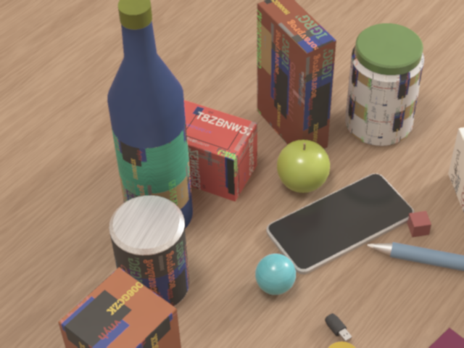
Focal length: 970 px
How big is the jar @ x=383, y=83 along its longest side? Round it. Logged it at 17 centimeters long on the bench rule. 17 centimeters
